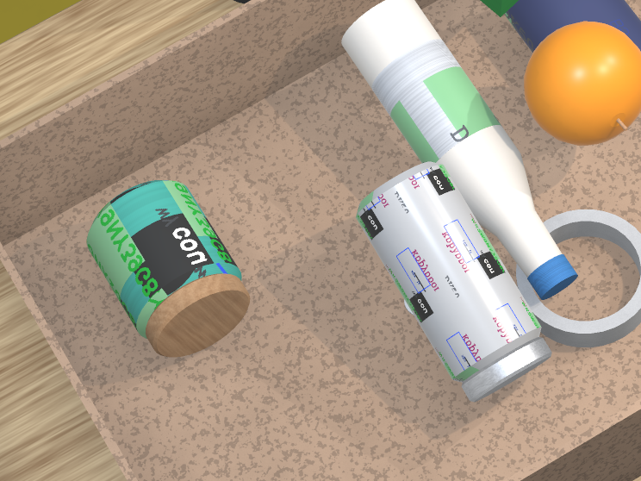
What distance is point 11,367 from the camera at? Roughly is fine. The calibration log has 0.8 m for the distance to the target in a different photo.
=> 1.6 m
